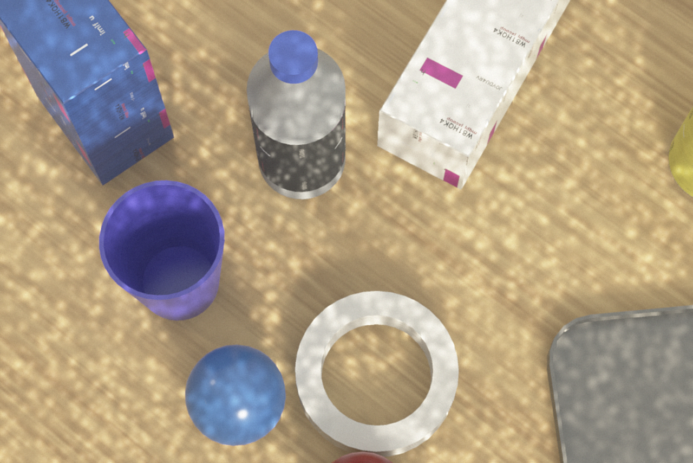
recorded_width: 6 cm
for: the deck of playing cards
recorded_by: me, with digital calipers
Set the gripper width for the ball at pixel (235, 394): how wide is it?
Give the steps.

Depth ≈ 89.0 cm
Opposite edges: (192, 419), (279, 370)
Span in pixels = √((279 − 192)² + (419 − 370)²) = 100 px
Focal length ≈ 1360 px
True span = depth × span in pixels ÷ focal length = 89.0 × 100 ÷ 1360 = 6.5 cm
